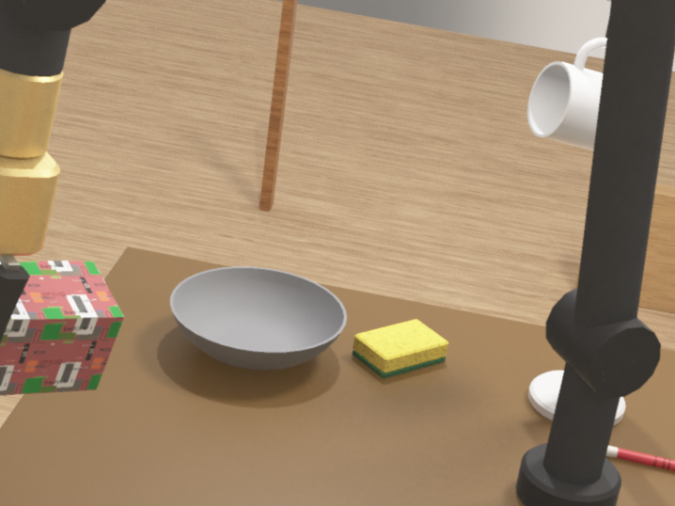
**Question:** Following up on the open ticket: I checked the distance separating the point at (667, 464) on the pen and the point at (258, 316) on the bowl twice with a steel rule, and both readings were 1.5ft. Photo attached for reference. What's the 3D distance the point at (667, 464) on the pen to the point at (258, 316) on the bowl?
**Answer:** 1.5ft

